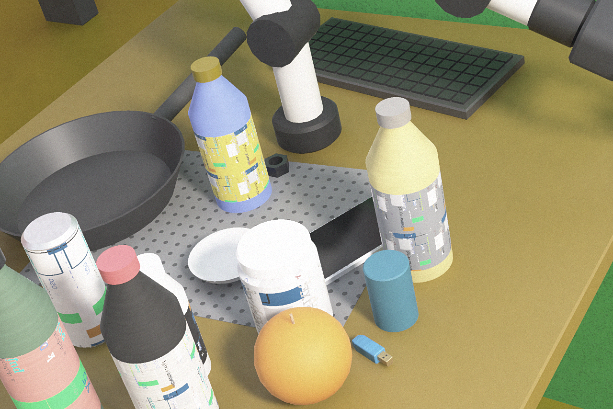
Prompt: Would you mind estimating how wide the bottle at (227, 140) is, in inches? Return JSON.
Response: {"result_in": 2.5}

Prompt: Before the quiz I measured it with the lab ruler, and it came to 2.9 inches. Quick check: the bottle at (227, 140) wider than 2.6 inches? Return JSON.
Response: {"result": true}

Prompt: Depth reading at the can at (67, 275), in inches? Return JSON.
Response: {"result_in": 43.1}

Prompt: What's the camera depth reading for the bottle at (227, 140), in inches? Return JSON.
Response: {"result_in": 48.9}

